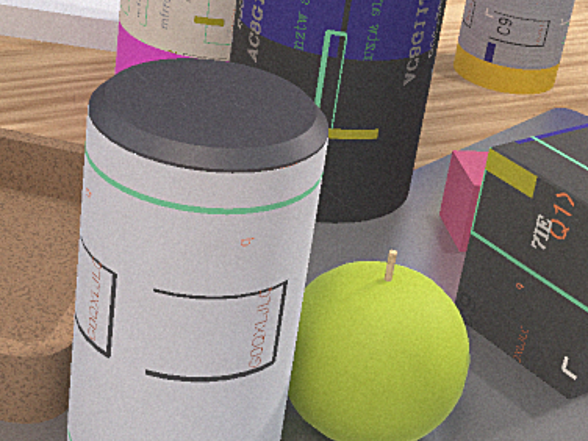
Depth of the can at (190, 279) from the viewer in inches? approximately 13.7 inches
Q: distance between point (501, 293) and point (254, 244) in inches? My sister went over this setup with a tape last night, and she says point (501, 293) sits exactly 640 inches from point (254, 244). About 6.5 inches, going by the photo. Is 640 inches a typo?
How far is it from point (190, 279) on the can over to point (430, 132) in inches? approximately 13 inches
